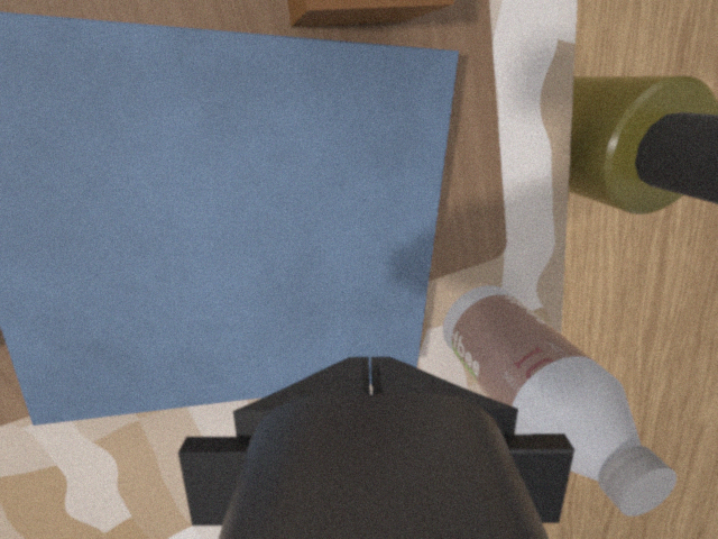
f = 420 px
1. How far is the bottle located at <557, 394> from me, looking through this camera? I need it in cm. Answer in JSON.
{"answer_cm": 21.9}
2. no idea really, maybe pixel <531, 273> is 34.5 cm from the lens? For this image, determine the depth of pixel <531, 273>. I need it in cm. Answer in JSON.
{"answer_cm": 32.3}
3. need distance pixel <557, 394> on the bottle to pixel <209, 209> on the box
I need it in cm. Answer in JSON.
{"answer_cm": 20.2}
